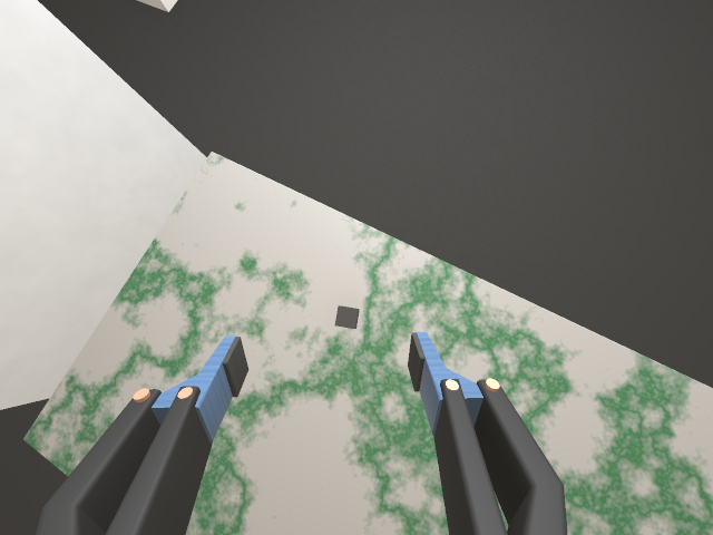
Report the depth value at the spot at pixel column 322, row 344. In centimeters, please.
45.1
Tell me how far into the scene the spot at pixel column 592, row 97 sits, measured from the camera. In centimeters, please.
115.6
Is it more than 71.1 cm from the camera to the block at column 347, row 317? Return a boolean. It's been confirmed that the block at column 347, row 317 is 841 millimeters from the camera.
True.
